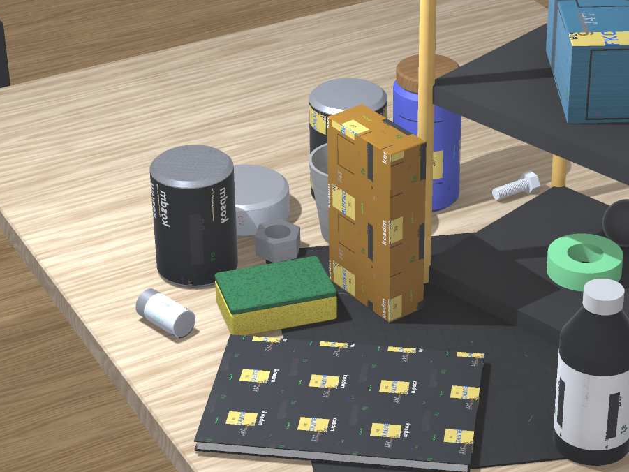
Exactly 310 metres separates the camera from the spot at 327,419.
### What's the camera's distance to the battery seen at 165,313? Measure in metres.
1.52 metres.

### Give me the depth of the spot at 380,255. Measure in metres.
1.51 metres.

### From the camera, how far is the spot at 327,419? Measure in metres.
That 310 metres doesn't fit this picture. I'd estimate 1.41 metres.

